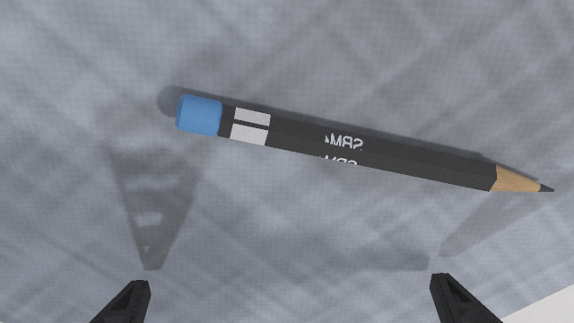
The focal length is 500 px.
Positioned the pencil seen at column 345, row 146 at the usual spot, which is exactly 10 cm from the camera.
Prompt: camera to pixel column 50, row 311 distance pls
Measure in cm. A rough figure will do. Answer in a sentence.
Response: It's 14 cm away.

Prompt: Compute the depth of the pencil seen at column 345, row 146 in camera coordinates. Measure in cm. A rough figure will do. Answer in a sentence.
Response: The stated value is 10 cm.

